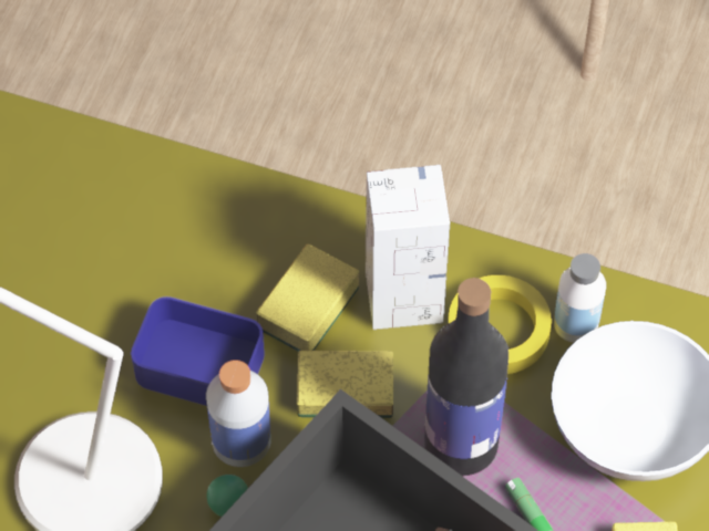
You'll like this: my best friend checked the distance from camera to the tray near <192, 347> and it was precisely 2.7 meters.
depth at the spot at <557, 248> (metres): 4.07
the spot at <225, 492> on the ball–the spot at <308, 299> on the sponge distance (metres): 0.28
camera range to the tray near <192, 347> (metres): 2.7
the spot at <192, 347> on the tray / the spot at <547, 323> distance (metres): 0.43
